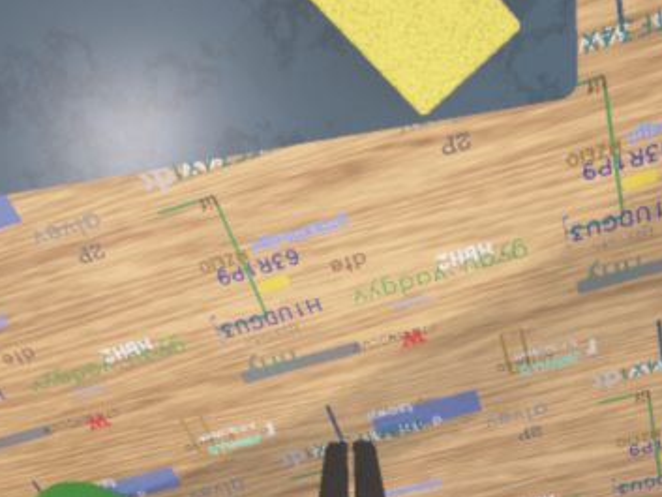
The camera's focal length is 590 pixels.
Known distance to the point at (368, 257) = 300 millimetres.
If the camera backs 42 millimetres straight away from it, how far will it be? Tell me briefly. It works out to 342 millimetres.
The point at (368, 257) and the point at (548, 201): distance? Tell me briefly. It comes to 93 millimetres.
